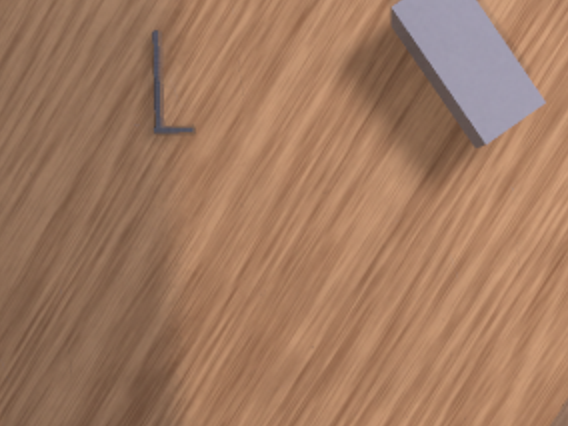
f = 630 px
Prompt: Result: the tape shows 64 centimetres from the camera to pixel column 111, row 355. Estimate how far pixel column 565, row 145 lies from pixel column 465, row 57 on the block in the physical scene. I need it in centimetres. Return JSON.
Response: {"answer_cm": 14.1}

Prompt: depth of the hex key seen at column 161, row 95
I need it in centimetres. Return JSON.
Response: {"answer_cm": 61.3}

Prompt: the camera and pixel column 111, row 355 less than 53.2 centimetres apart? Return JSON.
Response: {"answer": false}

